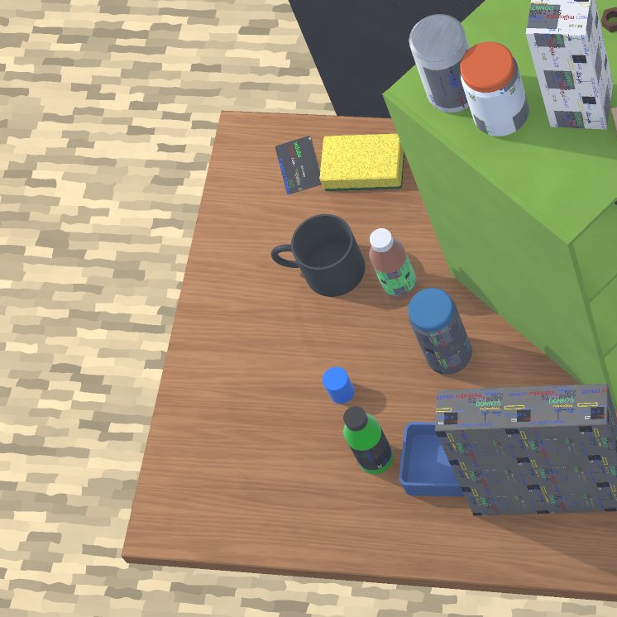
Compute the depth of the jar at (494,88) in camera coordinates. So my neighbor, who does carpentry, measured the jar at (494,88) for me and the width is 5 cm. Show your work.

Actual size ≈ 5.0 cm, as given
Edges: (466, 97), (521, 80)
Apparent size = √((521 - 466)² + (97 - 80)²) = 58 px
Focal length ≈ 2320 px
Depth = focal length × actual size / apparent size = 2320 × 5.0 / 58 = 200.0 cm
